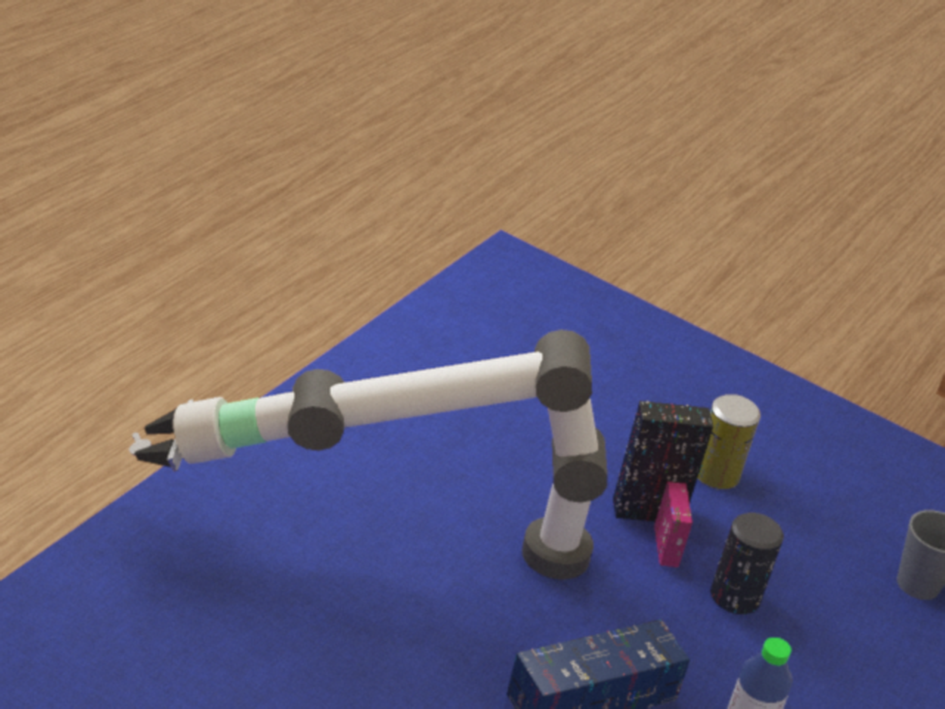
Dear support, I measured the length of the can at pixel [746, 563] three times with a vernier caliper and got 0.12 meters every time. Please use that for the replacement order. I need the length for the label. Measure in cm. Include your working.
Real size ≈ 12.0 cm (given)
No estimate is needed, so the answer is 12.0 cm.
